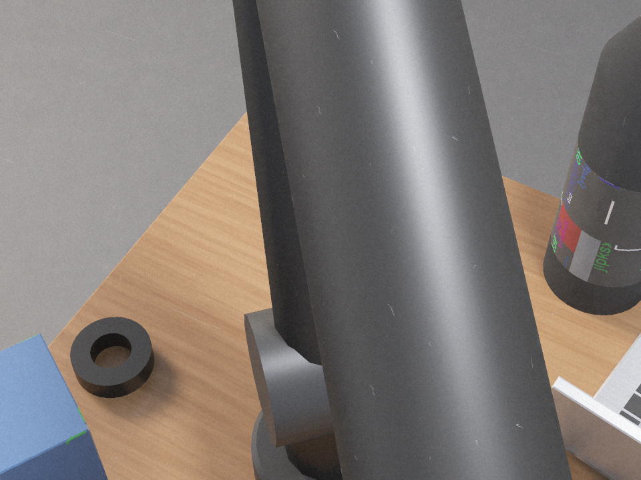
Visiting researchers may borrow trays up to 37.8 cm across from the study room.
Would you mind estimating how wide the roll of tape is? 6.2 cm
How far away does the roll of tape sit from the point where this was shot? 81.6 cm
